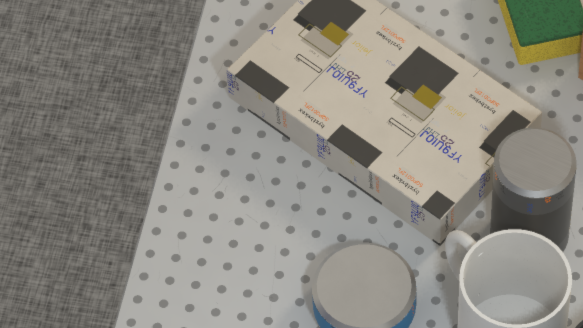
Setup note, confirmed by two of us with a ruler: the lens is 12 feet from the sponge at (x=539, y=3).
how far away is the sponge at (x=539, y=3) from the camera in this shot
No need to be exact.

12 feet

